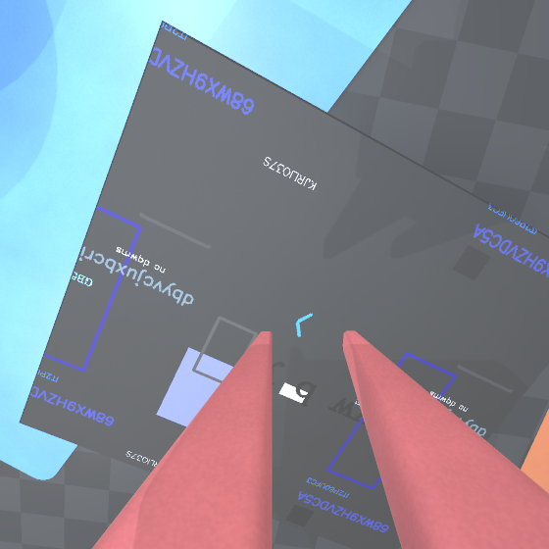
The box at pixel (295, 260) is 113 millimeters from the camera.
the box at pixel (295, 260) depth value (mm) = 113
